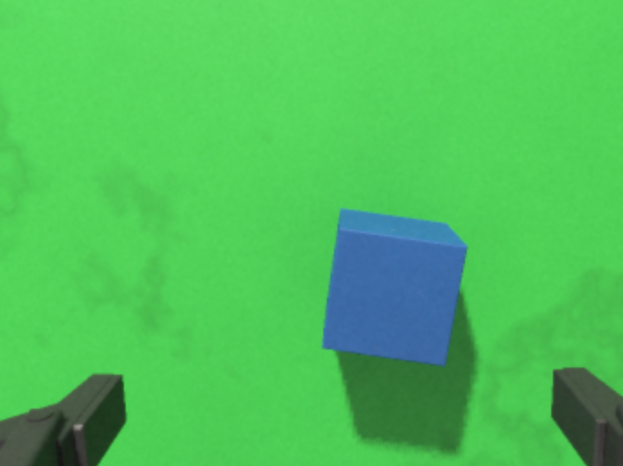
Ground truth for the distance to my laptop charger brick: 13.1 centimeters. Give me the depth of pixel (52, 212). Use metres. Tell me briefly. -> Pixel (52, 212) has a depth from the camera of 0.182m.
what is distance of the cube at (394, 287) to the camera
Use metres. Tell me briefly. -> Relative to the camera, the cube at (394, 287) sits at a depth of 0.148m.
